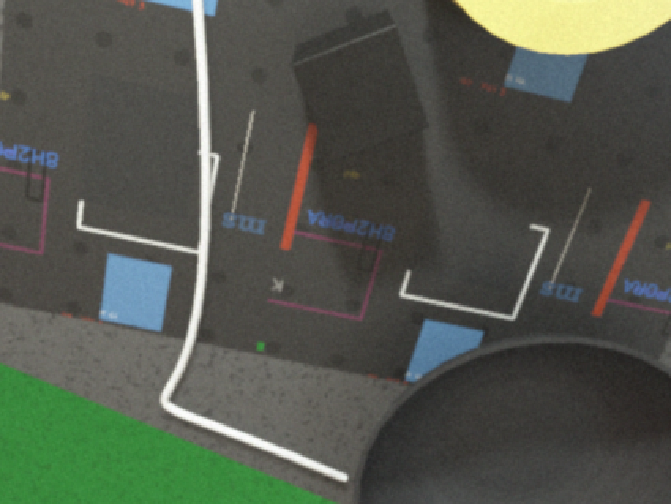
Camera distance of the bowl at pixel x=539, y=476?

Its depth is about 42.2 cm.

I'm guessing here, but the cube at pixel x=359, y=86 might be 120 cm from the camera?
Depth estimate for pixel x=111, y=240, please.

Roughly 36.1 cm.

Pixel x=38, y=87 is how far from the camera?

Estimated at 32.8 cm.

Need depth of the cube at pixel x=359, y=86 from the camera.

28.7 cm or so.

